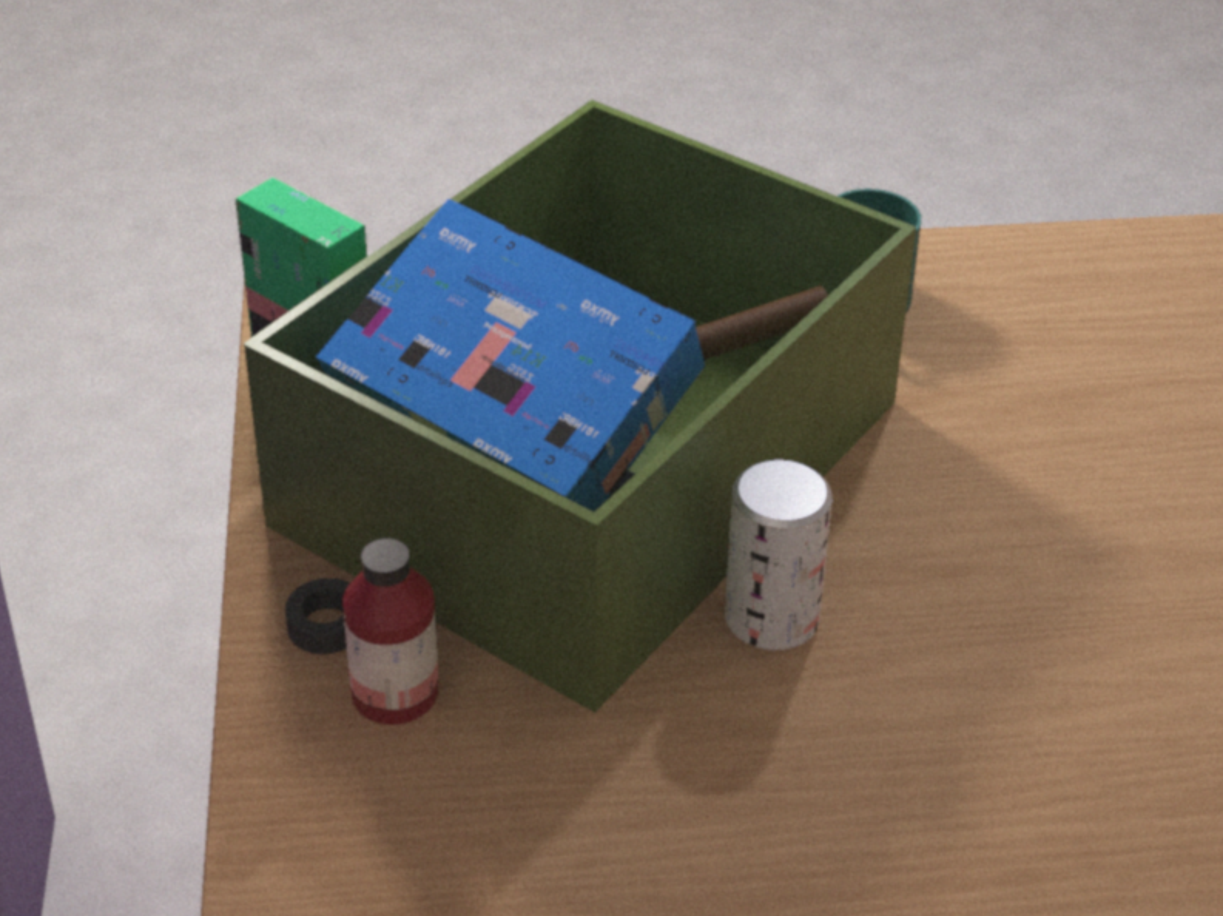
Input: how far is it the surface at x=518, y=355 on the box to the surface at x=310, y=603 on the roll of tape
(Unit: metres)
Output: 0.23
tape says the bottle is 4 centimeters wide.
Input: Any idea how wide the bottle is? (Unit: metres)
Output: 0.04
